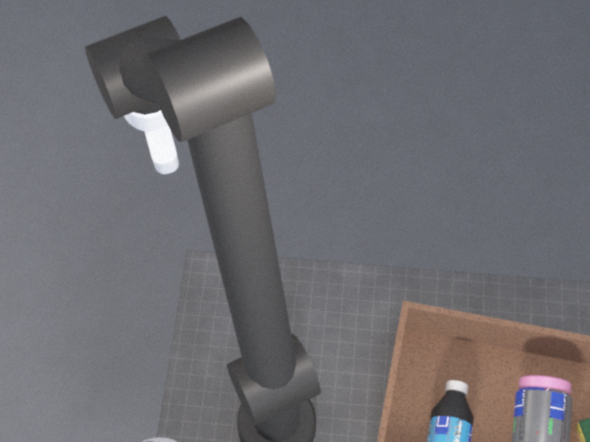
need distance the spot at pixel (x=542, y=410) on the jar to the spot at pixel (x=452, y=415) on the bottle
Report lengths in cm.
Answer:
~11 cm
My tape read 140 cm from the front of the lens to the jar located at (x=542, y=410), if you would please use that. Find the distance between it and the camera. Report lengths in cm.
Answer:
140 cm
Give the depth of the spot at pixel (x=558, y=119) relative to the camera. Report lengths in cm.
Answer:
~249 cm
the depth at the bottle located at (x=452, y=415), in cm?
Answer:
~143 cm
